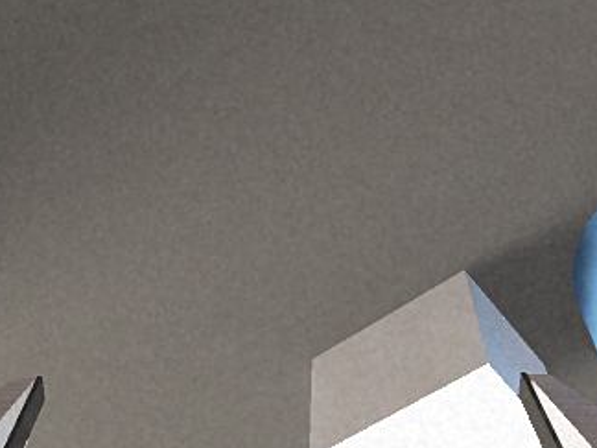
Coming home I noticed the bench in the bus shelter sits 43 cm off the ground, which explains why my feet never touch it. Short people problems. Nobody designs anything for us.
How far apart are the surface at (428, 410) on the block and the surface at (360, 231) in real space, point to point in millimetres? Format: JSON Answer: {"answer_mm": 65}
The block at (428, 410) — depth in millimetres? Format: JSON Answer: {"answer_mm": 262}
